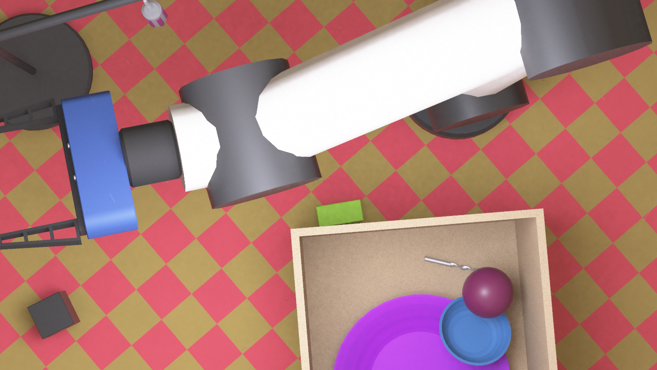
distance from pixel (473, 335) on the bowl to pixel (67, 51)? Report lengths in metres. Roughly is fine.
0.6

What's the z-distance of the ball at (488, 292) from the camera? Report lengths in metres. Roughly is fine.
1.5

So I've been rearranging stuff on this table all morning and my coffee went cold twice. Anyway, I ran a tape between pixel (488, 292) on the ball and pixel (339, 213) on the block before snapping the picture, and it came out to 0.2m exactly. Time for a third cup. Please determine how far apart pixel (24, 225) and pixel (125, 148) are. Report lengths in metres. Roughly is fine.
0.4

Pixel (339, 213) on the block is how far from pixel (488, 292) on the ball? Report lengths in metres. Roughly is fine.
0.2

